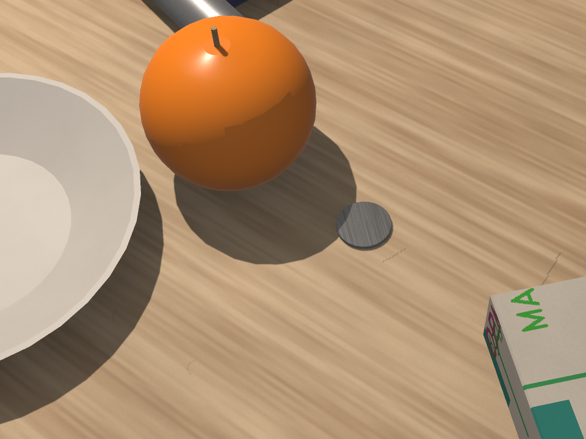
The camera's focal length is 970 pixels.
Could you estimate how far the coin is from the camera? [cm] Approximately 44.3cm
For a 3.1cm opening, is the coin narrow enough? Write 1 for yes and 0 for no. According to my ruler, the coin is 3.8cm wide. 0
